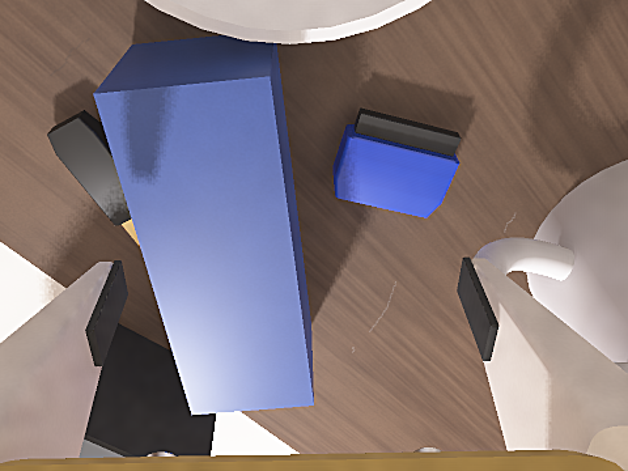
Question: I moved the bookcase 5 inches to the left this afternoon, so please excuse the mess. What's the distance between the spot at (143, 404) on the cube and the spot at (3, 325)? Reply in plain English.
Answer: My estimate is 2.5 inches.

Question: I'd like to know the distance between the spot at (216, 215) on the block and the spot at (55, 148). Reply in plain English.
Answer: 2.3 inches or so.

